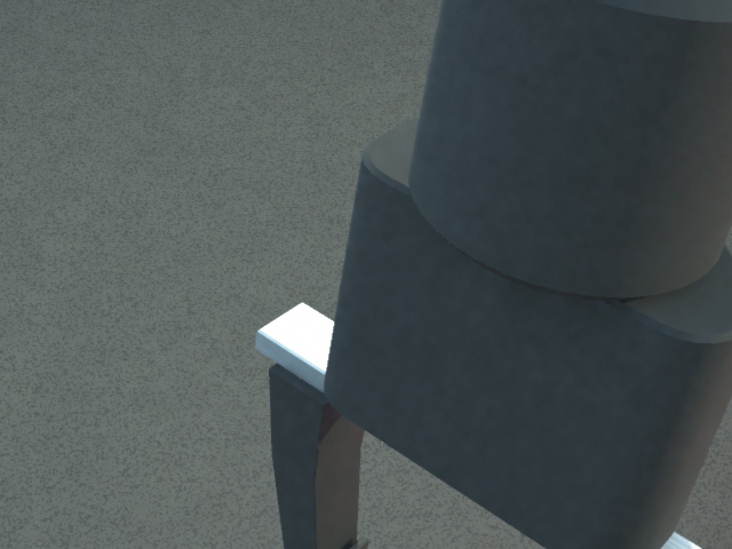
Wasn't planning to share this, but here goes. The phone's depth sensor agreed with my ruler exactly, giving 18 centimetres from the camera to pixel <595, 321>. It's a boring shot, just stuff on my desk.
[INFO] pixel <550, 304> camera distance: 18.4 centimetres
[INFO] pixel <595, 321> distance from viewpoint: 18 centimetres
